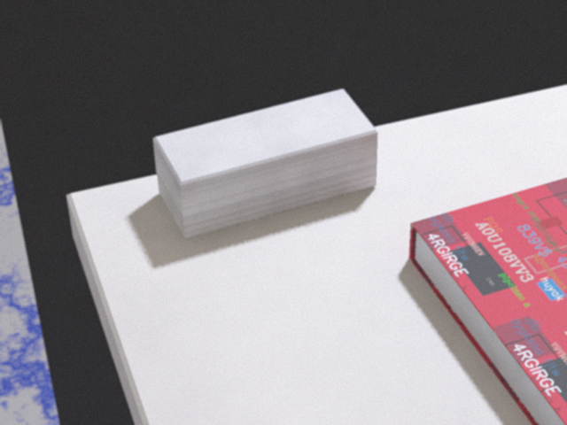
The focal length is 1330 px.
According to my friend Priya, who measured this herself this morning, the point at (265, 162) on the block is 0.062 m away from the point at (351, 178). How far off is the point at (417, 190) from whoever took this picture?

0.807 m.

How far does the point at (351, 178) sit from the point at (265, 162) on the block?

0.062 m.

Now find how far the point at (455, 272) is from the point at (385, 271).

0.055 m.

